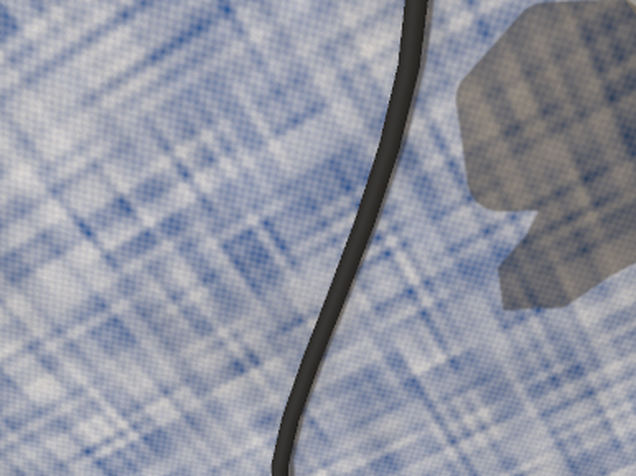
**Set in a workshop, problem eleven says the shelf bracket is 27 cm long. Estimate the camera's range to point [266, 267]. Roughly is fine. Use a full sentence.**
The depth of point [266, 267] is 18 cm.

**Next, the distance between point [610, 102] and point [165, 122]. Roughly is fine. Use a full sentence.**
Between point [610, 102] and point [165, 122], the distance is 11 cm.

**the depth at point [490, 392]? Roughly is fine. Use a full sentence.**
In camera coordinates, point [490, 392] has a depth of 19 cm.

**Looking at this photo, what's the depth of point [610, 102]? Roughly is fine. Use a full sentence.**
In camera coordinates, point [610, 102] has a depth of 16 cm.

